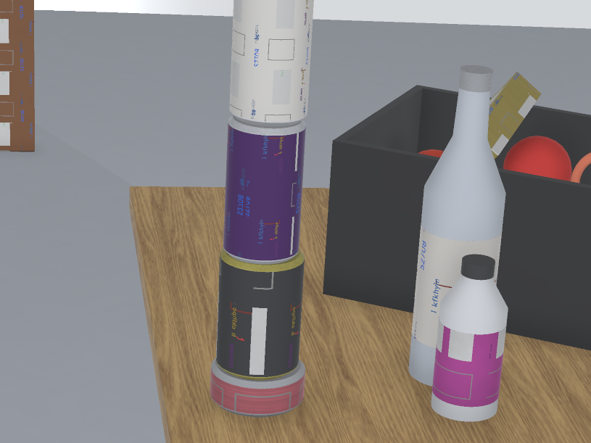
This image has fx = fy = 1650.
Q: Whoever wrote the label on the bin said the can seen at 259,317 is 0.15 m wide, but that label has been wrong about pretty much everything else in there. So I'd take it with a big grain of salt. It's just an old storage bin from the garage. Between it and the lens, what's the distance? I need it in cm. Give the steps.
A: Physical size ≈ 7.2 cm
Edges: (217, 312), (300, 315)
Size in pixels = sqrt((300 - 217)^2 + (315 - 312)^2) = 83 px
Distance = focal length * physical size / size in pixels = 1650 * 7.2 / 83 = 143.1 cm
